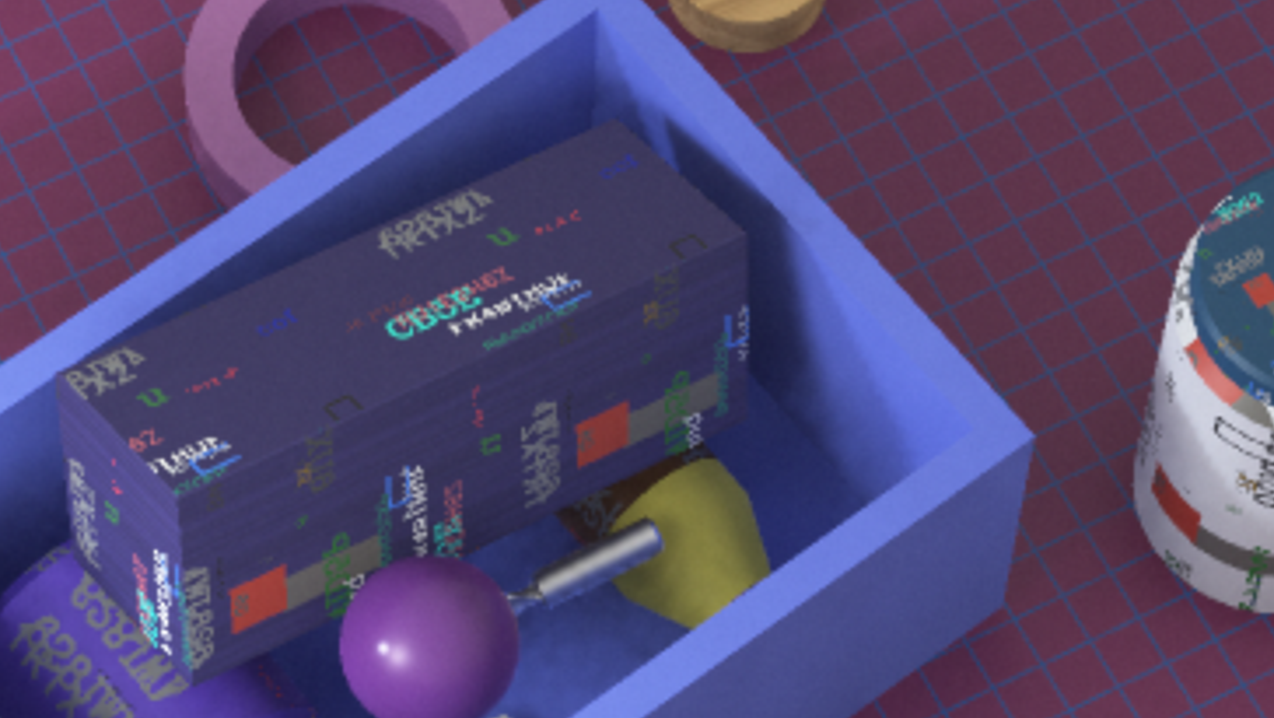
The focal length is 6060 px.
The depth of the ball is 1.71 m.
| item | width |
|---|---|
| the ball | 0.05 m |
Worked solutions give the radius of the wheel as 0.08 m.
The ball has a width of 0.05 m.
